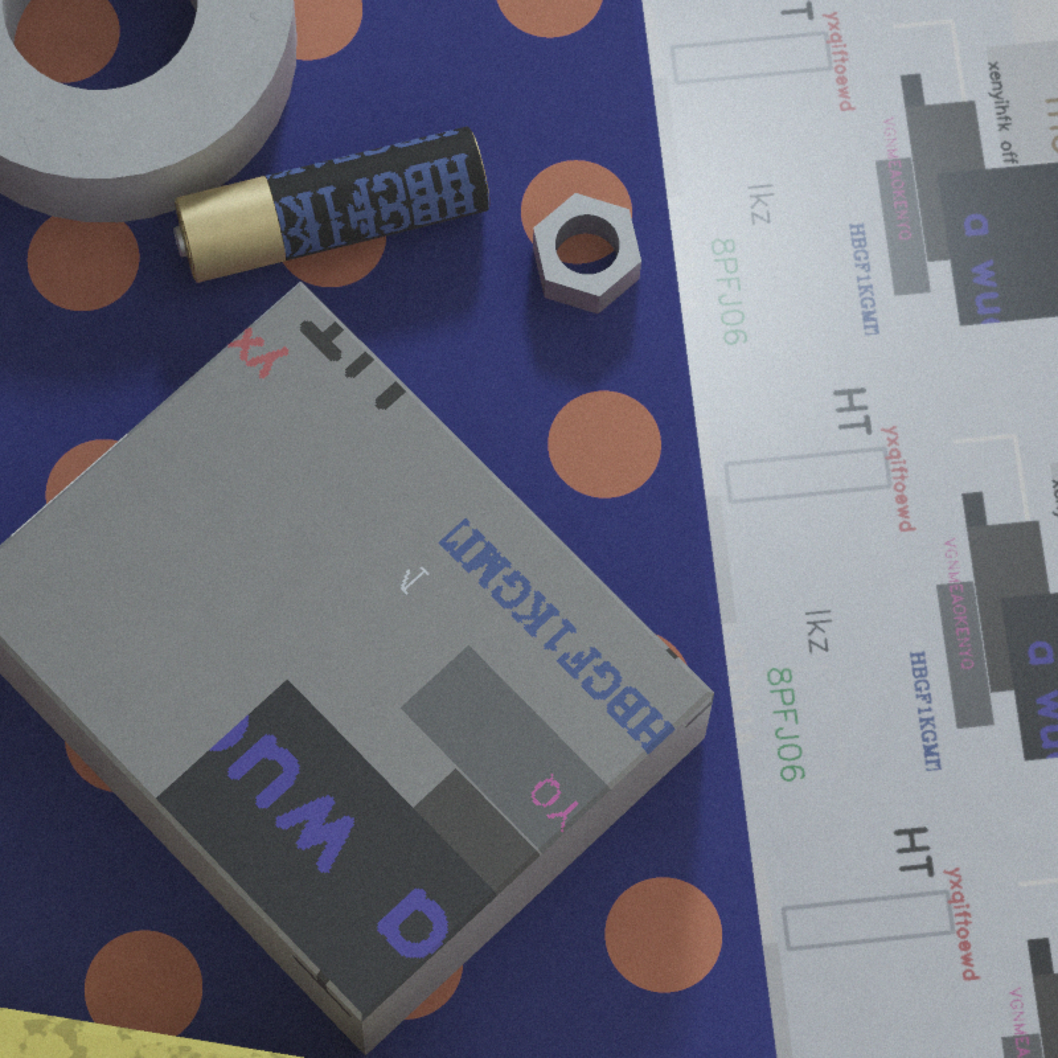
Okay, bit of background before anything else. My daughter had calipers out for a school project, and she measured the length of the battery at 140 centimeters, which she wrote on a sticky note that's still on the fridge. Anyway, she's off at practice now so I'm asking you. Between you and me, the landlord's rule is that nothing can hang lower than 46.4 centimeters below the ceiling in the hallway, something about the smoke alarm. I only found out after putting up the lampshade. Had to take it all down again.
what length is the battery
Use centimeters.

That 140 centimeters doesn't fit this picture. I'd estimate 5.1 centimeters.

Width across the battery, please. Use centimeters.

1.4 centimeters

